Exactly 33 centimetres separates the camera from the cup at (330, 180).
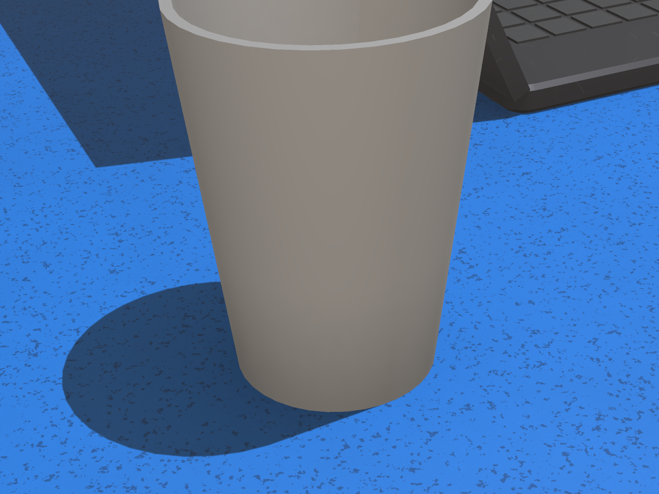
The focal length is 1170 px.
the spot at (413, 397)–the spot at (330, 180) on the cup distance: 9.5 centimetres.
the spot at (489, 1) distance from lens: 33.6 centimetres.
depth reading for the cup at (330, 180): 33 centimetres.
